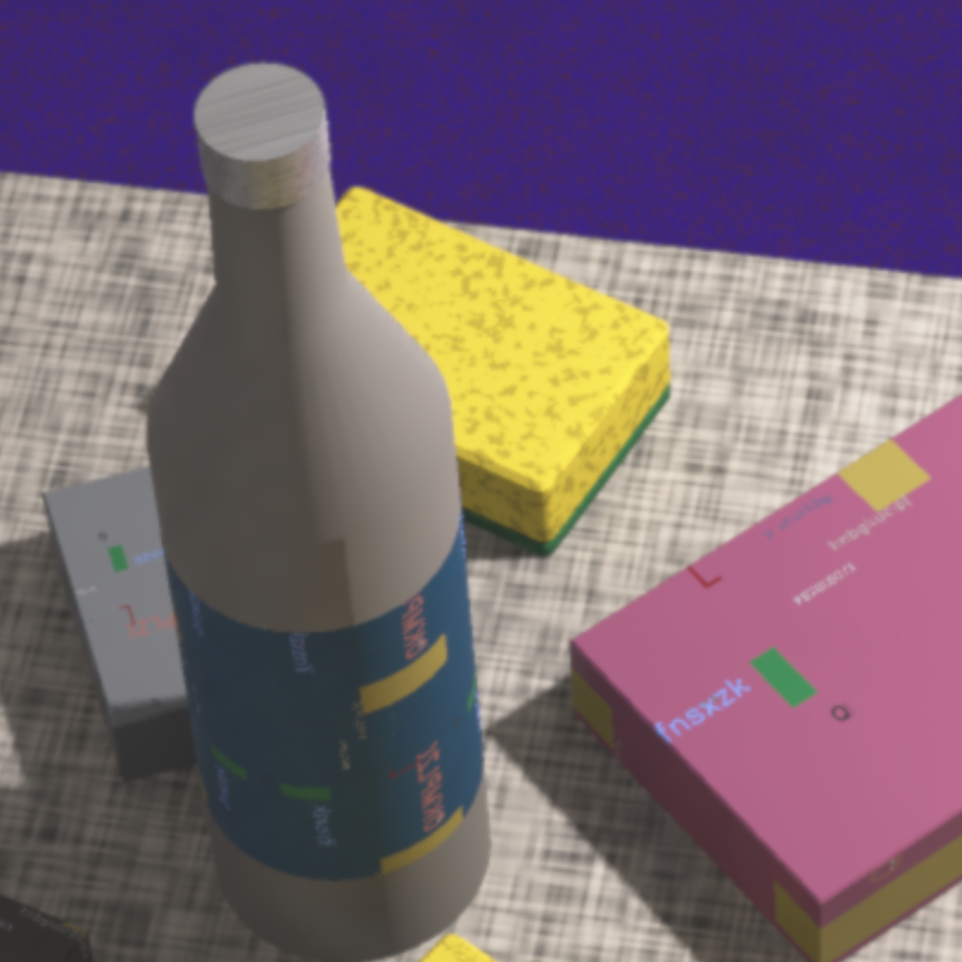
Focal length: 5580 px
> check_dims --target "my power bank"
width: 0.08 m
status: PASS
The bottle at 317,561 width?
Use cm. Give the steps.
Depth: about 138.3 cm
Opposite edges: (160, 531), (459, 494)
Apparent size = sqrt((459 - 160)^2 + (531 - 494)^2) = 301 px
Actual size = depth * apparent size / focal length = 138.3 * 301 / 5580 = 7.5 cm
